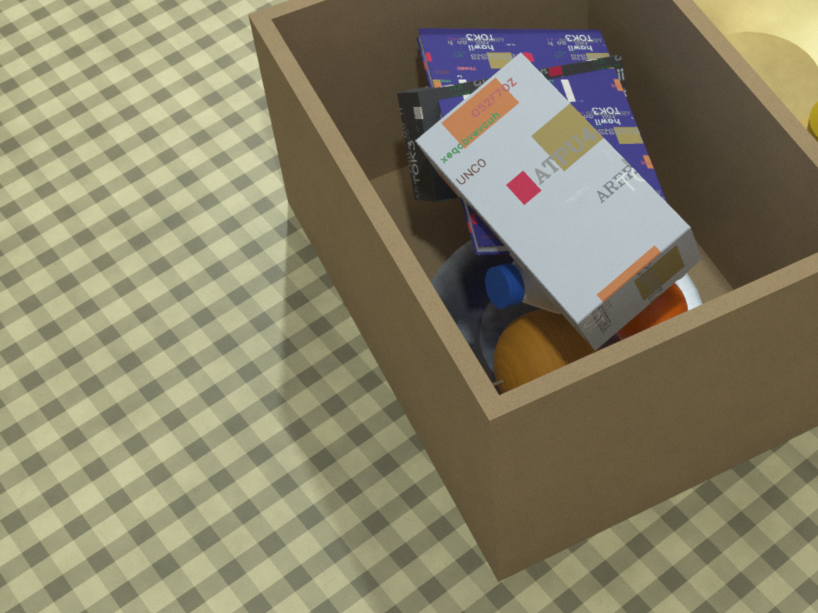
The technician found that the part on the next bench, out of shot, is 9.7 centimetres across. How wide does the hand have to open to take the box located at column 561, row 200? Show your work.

Depth ~ 98.2 cm
Opposite edges: (505, 246), (615, 150)
Size in pixels = sqrt((615 - 505)**2 + (246 - 150)**2) = 146 px
Focal length ~ 1470 px
Physical size = depth * size in pixels / focal length = 98.2 * 146 / 1470 = 9.8 cm
